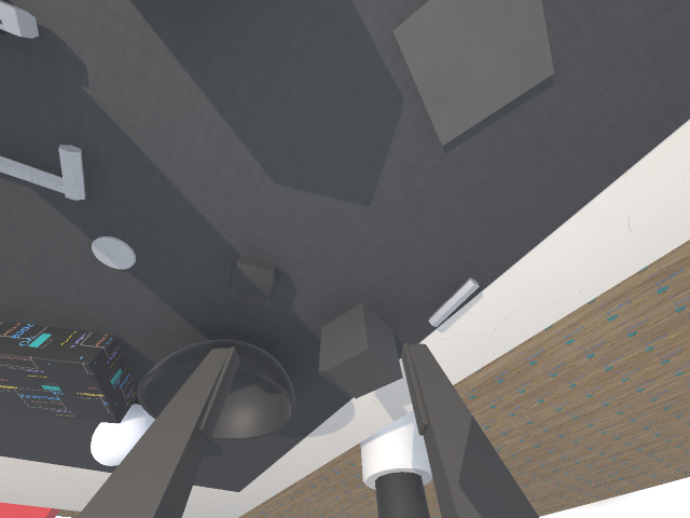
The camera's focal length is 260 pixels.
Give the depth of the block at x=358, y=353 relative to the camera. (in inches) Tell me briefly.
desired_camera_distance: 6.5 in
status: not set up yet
The camera is 5.9 in from the block at x=358, y=353.

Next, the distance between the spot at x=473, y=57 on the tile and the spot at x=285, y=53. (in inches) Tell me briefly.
It comes to 3 in.

